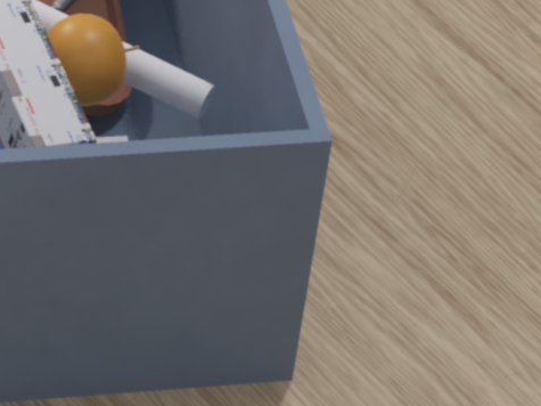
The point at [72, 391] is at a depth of 9.7ft.
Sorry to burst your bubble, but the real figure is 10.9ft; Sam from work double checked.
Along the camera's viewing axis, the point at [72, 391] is 10.9ft out.
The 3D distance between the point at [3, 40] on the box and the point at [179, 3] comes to 1ft.
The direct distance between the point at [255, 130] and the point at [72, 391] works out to 0.8ft.
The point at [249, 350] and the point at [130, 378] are 0.3ft apart.
